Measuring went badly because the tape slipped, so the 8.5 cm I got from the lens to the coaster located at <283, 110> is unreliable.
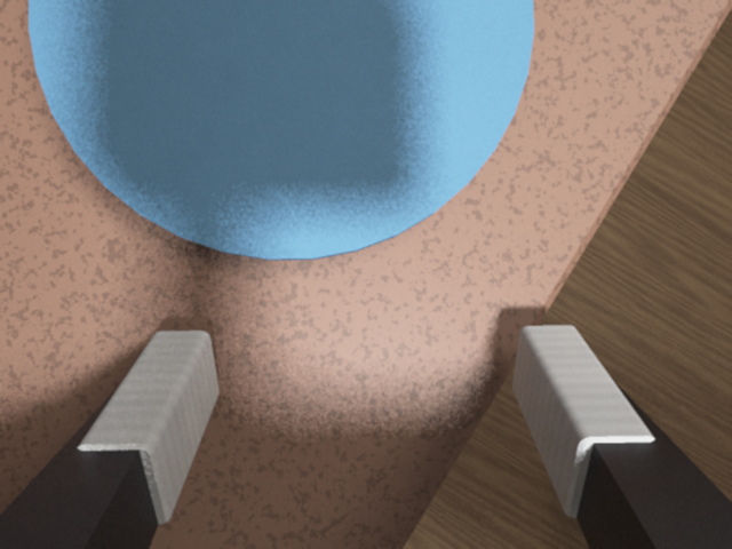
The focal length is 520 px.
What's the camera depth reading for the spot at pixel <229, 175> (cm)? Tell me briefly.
The camera sees the spot at pixel <229, 175> at a depth of 9.8 cm.
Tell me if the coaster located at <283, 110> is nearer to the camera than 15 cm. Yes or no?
yes
